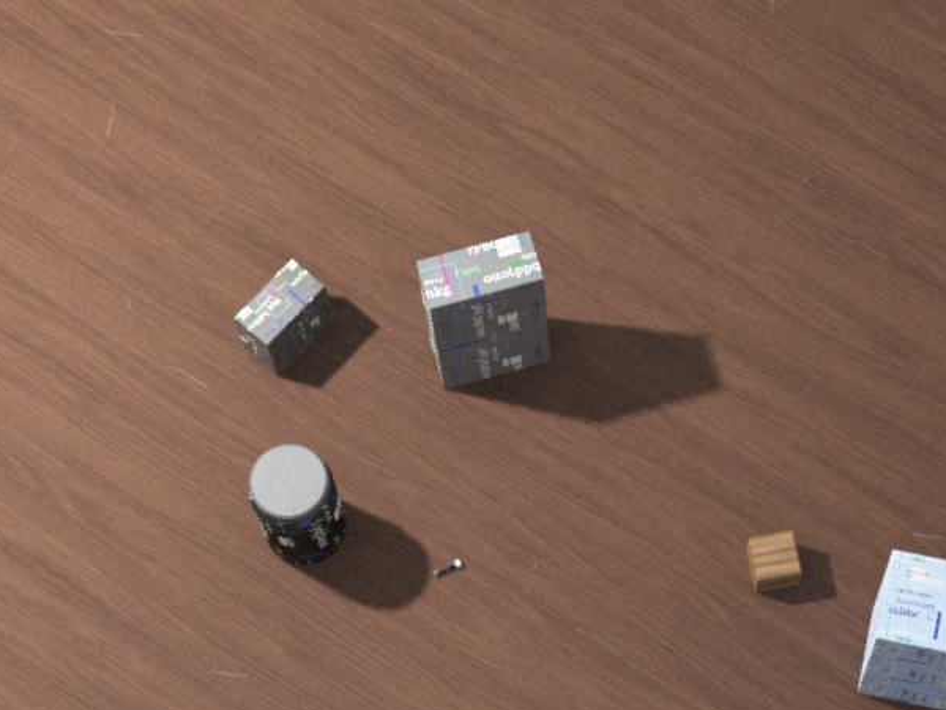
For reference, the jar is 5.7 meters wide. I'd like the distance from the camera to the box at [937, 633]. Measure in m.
1.97 meters
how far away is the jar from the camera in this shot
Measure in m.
2.05 meters
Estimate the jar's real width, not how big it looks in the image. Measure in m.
Roughly 0.06 meters. The 5.7 meters figure must have the wrong number or unit.
